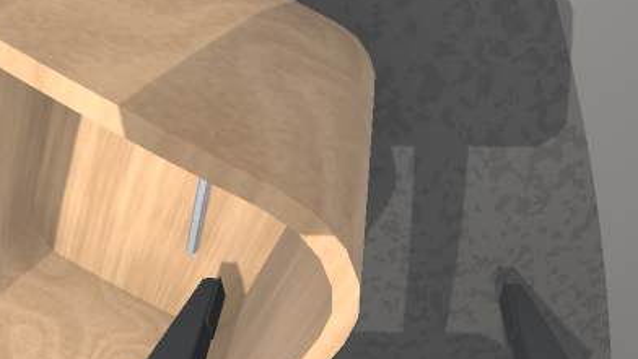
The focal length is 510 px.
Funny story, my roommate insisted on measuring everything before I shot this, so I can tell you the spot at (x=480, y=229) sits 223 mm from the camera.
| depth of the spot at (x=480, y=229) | 223 mm |
